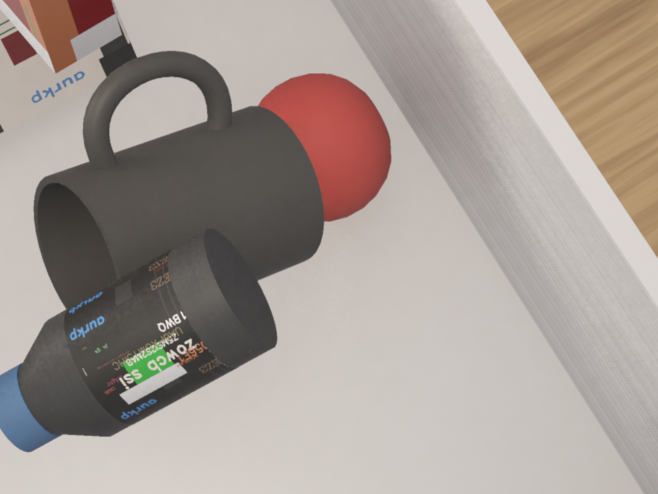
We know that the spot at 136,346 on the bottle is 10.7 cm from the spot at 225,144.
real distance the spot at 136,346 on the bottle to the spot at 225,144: 10.7 cm
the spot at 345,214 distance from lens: 70.7 cm
